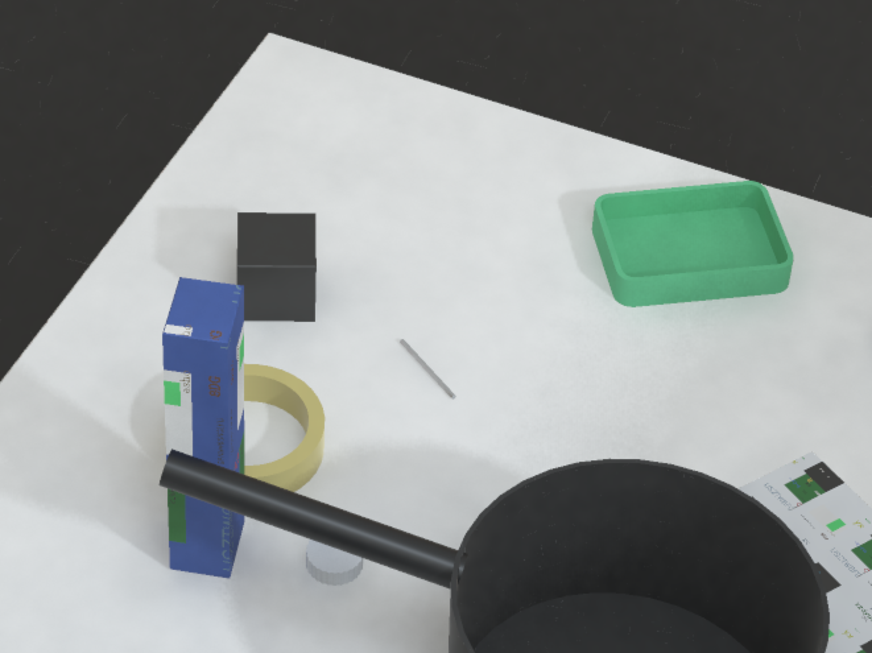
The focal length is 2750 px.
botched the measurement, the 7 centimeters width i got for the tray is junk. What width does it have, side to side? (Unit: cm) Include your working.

Distance ≈ 180.5 cm
Endpoints: (599, 252), (785, 235)
Apparent size = √((785 - 599)² + (252 - 235)²) = 187 px
True size = distance · apparent size / focal length = 180.5 · 187 / 2750 = 12.3 cm
